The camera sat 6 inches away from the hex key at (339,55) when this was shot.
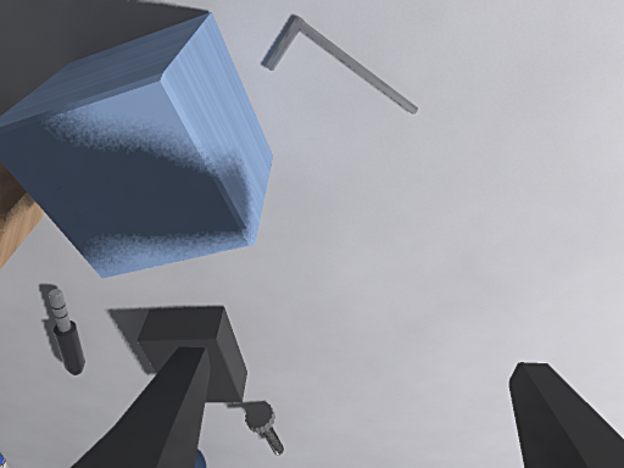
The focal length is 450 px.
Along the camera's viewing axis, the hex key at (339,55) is 6 inches out.
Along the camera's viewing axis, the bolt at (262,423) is 11.4 inches out.
